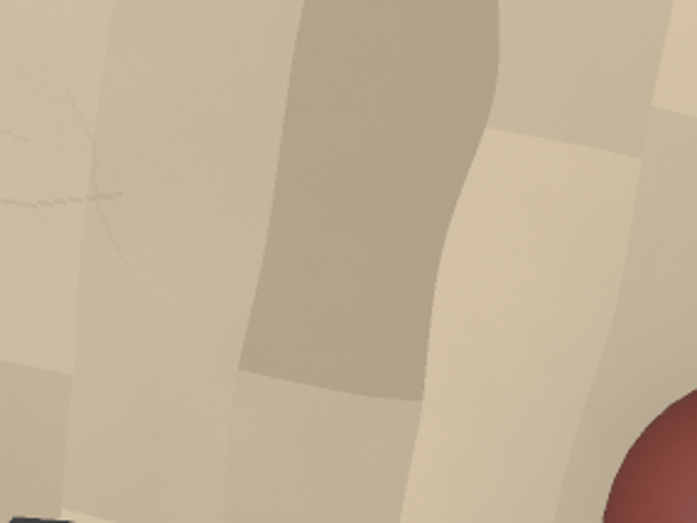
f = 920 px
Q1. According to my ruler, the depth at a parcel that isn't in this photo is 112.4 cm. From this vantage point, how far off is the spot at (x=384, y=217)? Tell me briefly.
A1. I'd estimate 15.7 cm.

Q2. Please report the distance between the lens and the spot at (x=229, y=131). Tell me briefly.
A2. 15.2 cm, roughly.

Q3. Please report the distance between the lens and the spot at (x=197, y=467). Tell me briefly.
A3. Estimated at 16.3 cm.

